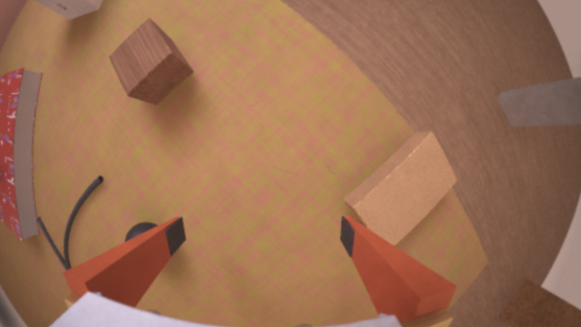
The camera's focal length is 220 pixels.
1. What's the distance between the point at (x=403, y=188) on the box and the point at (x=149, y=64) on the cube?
19.2 centimeters
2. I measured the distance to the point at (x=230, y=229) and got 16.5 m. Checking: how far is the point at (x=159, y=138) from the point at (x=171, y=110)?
2.5 centimeters
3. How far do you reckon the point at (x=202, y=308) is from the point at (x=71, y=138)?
22.1 centimeters
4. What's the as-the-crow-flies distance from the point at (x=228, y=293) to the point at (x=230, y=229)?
6.5 centimeters
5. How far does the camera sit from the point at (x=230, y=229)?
That 16.5 m doesn't fit this picture. I'd estimate 16.5 centimeters.
